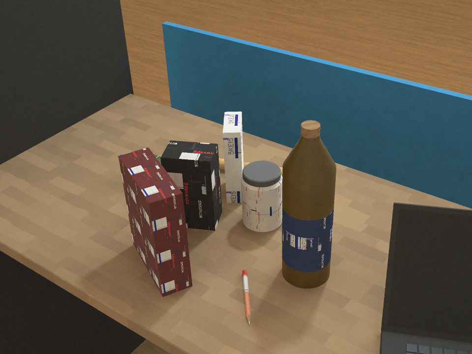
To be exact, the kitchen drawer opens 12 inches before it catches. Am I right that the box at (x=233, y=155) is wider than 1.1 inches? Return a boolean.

True

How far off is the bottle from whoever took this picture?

39.9 inches

